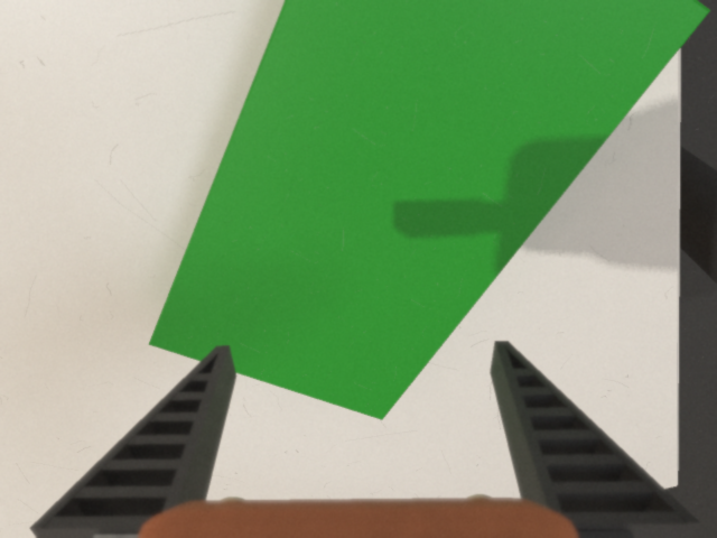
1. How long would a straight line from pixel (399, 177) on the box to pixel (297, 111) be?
About 4.2 cm.
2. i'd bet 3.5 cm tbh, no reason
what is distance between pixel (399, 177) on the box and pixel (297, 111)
About 4.2 cm.
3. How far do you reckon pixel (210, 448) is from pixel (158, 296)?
About 14.8 cm.
